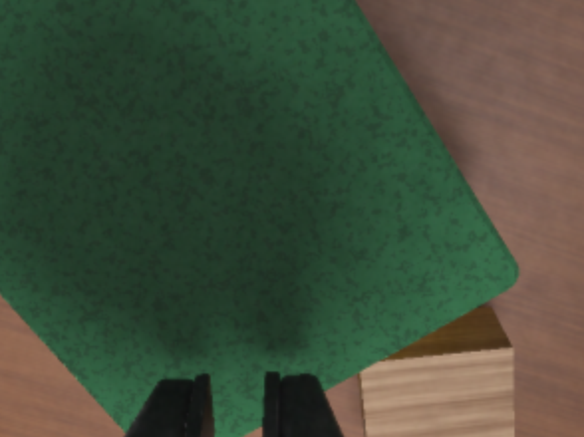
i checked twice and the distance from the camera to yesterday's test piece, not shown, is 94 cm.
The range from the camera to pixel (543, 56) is 14 cm.
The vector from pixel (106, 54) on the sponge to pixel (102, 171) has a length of 2 cm.
